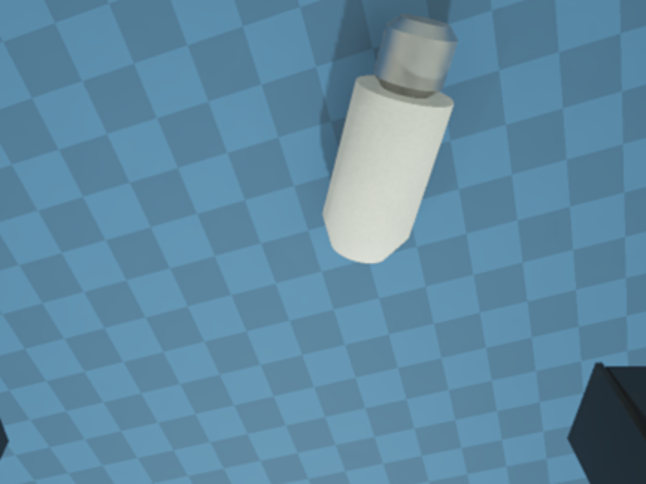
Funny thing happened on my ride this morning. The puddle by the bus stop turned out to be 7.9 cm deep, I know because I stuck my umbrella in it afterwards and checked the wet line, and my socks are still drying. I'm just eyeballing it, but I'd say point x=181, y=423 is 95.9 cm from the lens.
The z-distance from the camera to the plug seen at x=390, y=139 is 12.6 cm.
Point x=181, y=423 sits 18.8 cm from the camera.
